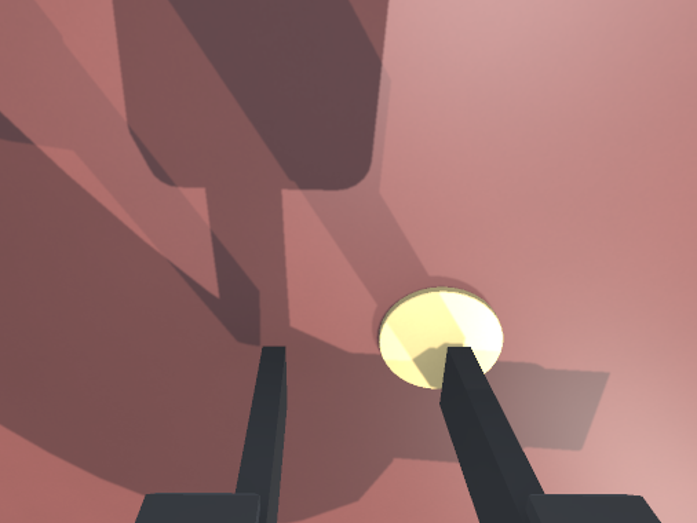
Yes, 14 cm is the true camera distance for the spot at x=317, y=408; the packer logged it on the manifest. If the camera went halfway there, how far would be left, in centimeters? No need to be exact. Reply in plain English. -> Going by the figure you gave, it's 7 cm.
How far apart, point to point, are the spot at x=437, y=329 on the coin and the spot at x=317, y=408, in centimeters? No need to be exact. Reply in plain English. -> I get 5 cm.
